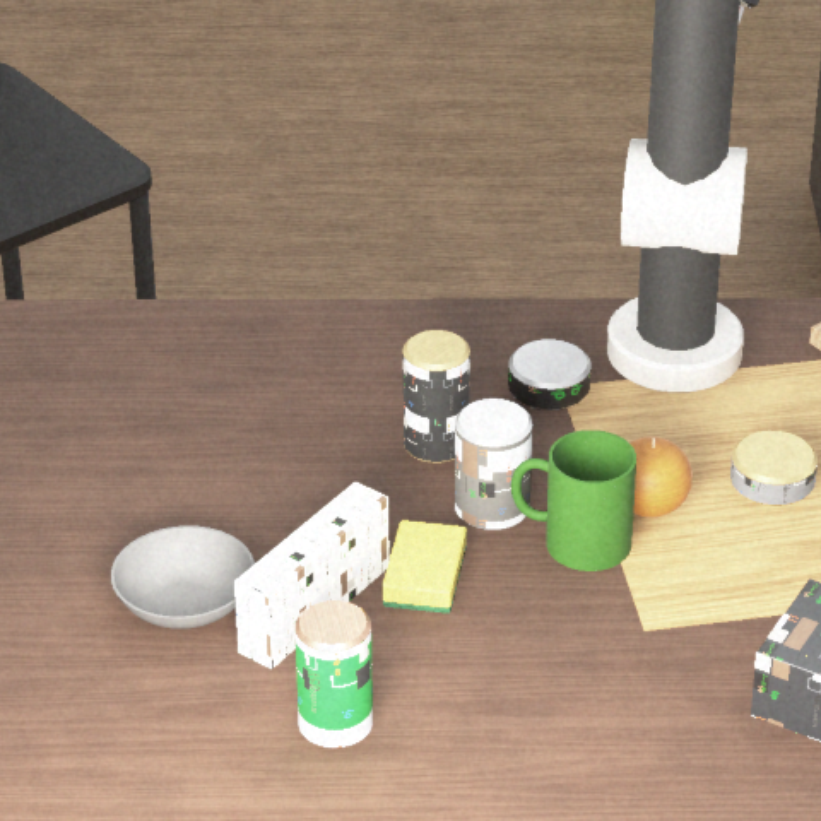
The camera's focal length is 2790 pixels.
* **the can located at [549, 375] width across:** 8 cm
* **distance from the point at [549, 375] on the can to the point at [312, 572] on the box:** 42 cm
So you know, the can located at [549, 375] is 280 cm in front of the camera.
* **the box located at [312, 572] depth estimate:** 249 cm
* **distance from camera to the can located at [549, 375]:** 280 cm
